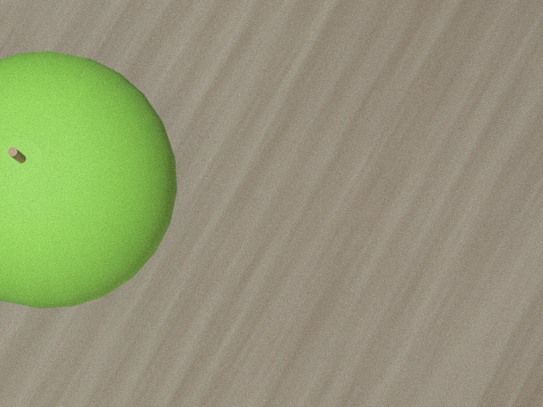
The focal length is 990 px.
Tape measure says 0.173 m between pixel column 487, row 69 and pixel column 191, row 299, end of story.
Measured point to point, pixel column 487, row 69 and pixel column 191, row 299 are 0.173 m apart.
